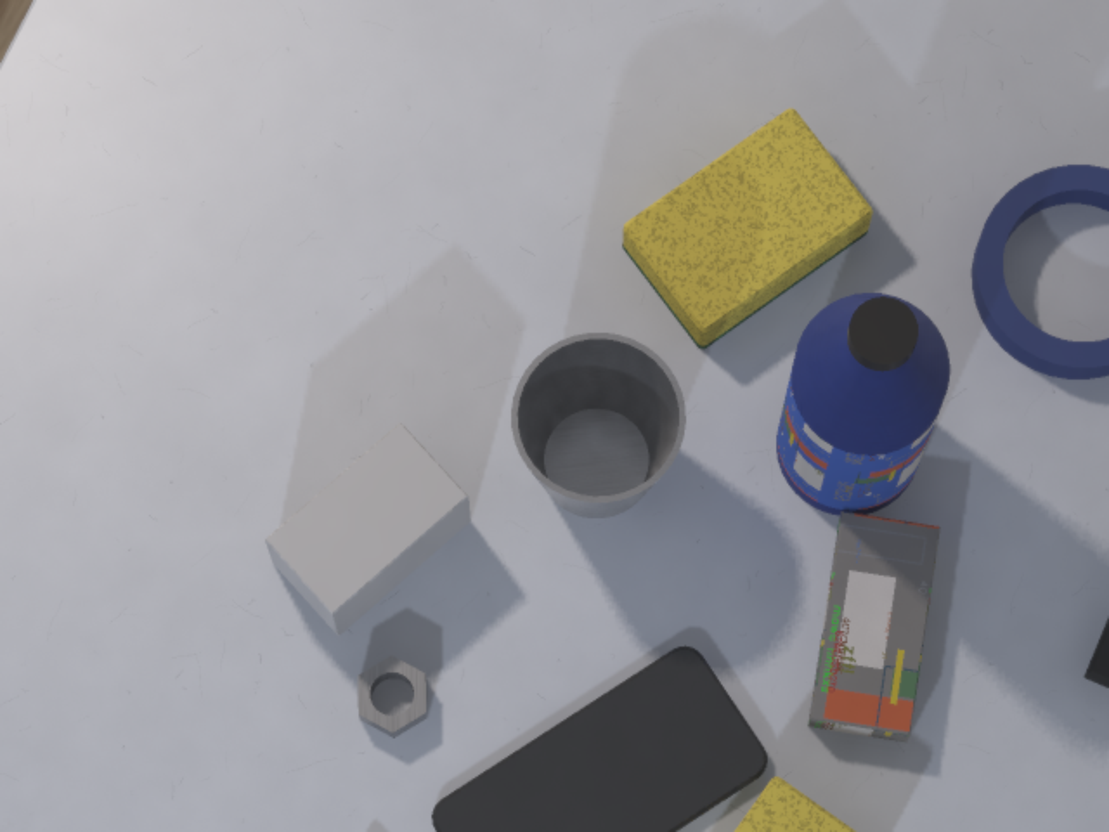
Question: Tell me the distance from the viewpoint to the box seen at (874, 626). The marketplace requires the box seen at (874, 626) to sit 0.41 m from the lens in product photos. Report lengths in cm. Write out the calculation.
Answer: True span ≈ 10.4 cm
Edges: (858, 733), (890, 519)
Apparent span = √((890 - 858)² + (733 - 519)²) = 216 px
Focal length ≈ 4150 px
Distance = focal length · true span / apparent span = 4150 · 10.4 / 216 = 199.8 cm
